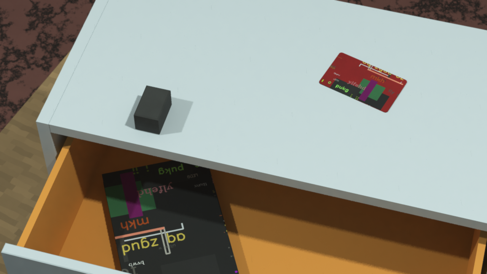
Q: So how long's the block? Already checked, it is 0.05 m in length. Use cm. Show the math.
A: True size ≈ 5.0 cm (as stated)
No estimate is needed, so the answer is 5.0 cm.
